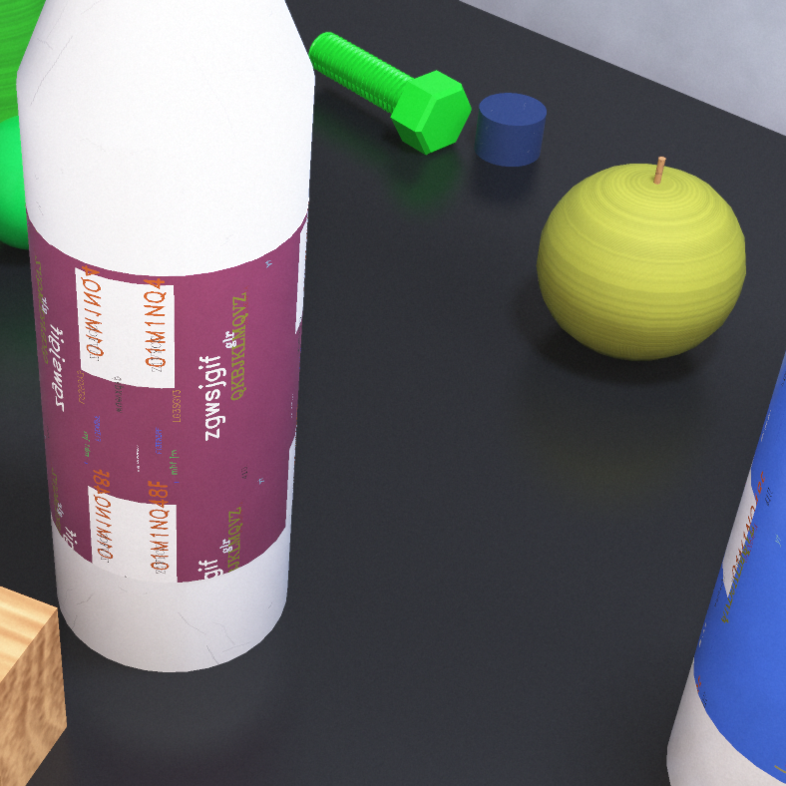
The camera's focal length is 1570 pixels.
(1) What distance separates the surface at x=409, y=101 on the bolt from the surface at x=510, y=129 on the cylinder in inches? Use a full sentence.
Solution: A string stretched from the surface at x=409, y=101 on the bolt to the surface at x=510, y=129 on the cylinder would measure 1.9 inches.
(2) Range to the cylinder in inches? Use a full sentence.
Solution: The depth of the cylinder is 27.9 inches.
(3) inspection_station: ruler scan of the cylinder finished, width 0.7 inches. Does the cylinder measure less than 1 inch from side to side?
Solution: yes
